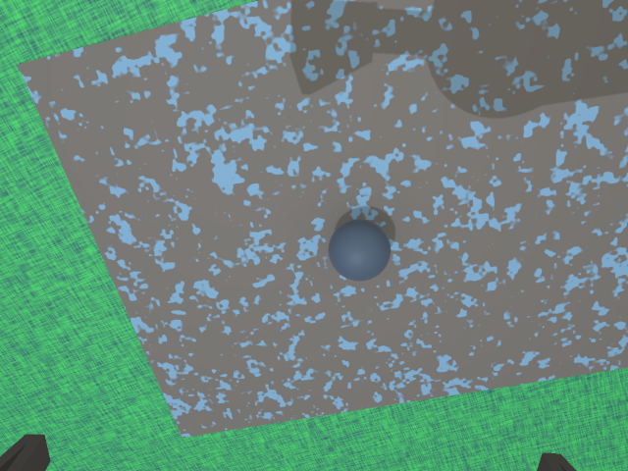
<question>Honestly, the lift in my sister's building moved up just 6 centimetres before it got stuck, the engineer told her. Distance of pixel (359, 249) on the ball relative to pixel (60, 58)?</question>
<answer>21.2 centimetres.</answer>
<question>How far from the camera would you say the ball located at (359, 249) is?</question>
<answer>30.2 centimetres.</answer>
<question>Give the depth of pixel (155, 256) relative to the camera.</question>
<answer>35.1 centimetres.</answer>
